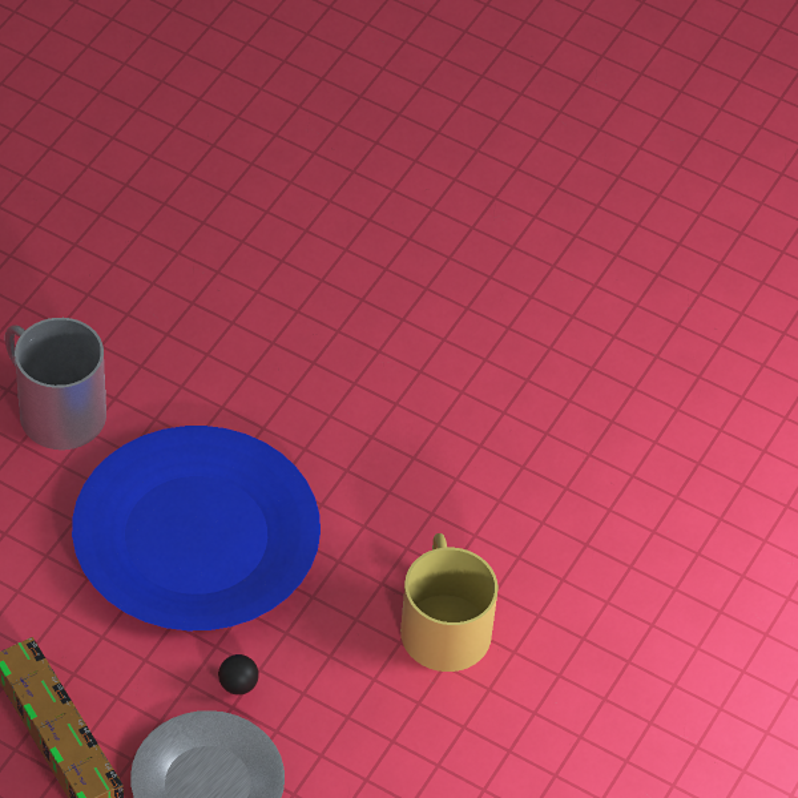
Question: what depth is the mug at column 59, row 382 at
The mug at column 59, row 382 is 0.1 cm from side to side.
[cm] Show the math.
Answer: 0.1 cm can't be right, so I'll go by the picture.
Real size ≈ 9.1 cm
Edge pixels: (17, 392), (103, 375)
Size in the image = √((103 − 17)² + (392 − 375)²) = 88 px
Focal length ≈ 3070 px
Depth = focal length × real size / size in the image = 3070 × 9.1 / 88 = 317.5 cm
